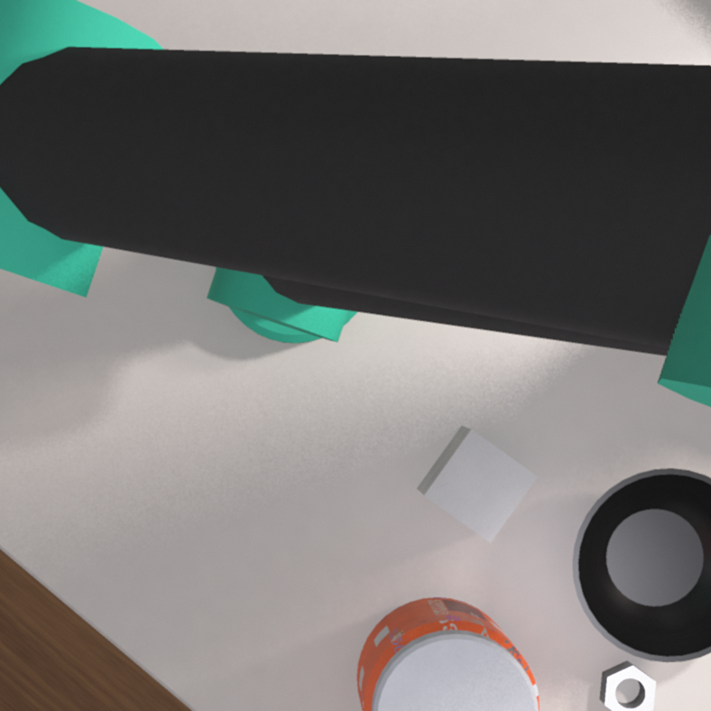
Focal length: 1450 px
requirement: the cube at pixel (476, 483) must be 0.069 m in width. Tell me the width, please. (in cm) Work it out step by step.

Depth ~ 74.3 cm
Edges: (439, 456), (513, 509)
Span in the image = sqrt((513 - 439)**2 + (509 - 456)**2) = 91 px
True span = depth * span in the image / focal length = 74.3 * 91 / 1450 = 4.7 cm
